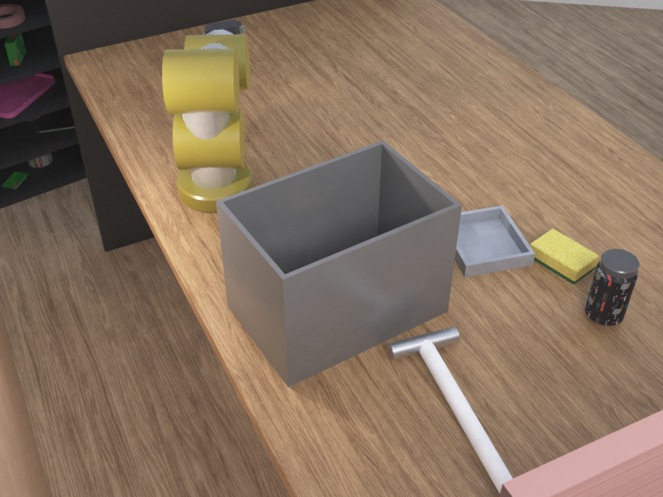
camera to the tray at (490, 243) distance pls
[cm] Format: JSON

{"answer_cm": 147.8}

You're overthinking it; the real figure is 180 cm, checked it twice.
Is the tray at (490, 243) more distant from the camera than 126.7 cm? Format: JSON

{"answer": true}

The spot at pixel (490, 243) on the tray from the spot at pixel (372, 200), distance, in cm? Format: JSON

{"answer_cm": 29.3}

